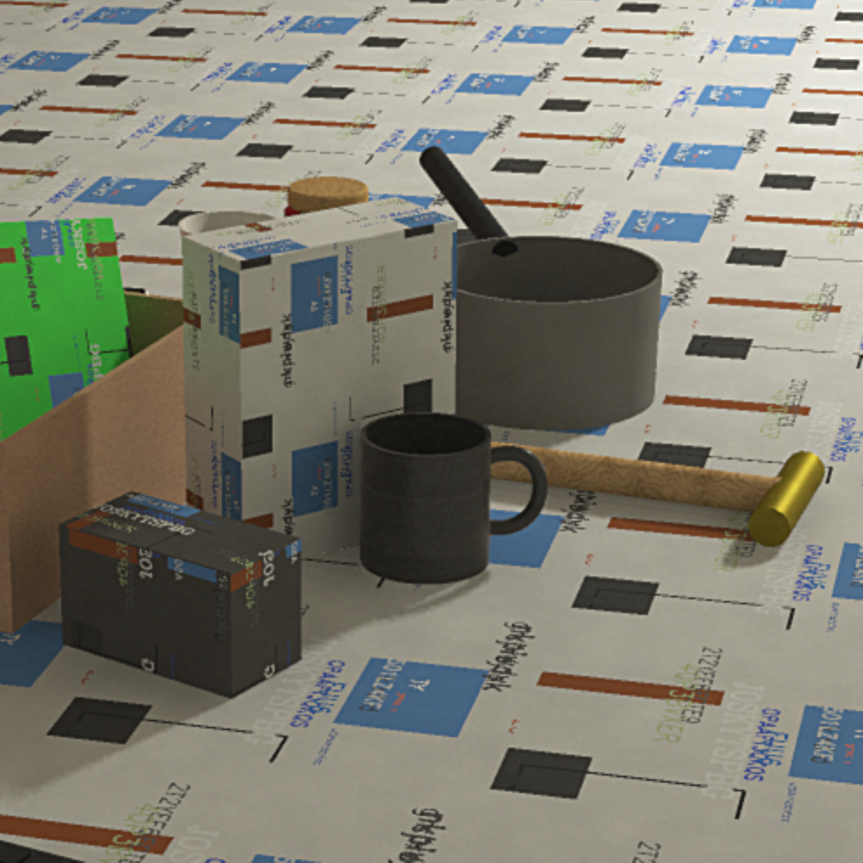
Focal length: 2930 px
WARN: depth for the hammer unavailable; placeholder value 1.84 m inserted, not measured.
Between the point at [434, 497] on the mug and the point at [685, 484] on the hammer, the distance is 0.21 m.
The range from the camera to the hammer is 1.92 m.
